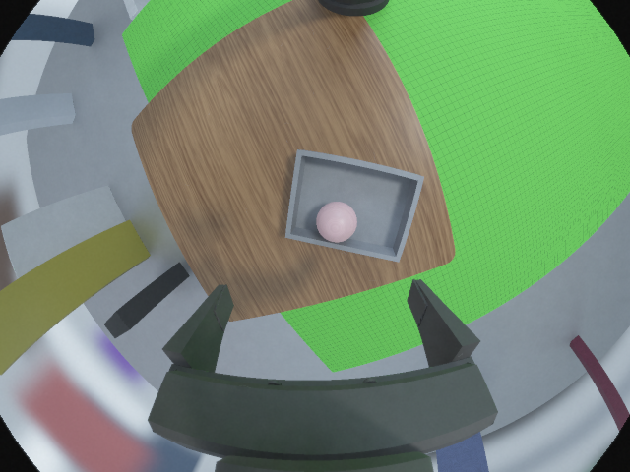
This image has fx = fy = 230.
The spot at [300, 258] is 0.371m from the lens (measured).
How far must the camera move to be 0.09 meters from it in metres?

0.281 meters

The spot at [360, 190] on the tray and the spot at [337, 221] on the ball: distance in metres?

0.07 meters

